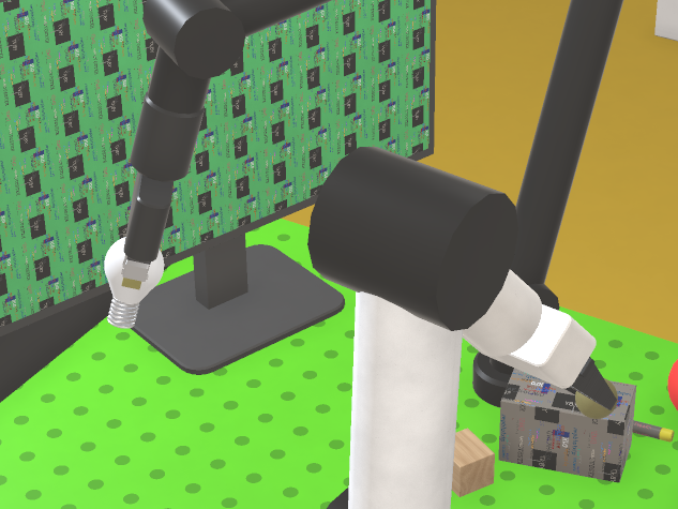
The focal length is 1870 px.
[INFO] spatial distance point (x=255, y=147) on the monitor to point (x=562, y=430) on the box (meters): 0.47
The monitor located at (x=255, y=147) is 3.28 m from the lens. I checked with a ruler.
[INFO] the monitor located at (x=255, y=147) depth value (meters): 3.28
